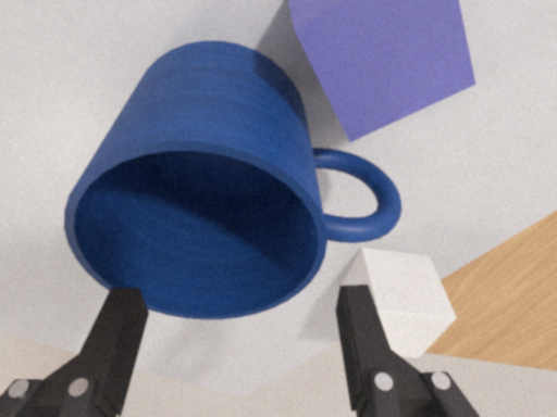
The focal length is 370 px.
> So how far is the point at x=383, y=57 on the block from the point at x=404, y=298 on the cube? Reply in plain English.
Estimated: 0.151 m.
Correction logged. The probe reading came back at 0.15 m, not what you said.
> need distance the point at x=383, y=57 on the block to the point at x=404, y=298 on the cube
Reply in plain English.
It comes to 0.15 m.
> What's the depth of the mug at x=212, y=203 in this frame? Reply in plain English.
The depth is 0.204 m.
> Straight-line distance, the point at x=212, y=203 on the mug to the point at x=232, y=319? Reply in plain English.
0.135 m
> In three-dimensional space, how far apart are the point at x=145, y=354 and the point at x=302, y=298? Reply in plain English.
Straight line: 0.161 m.
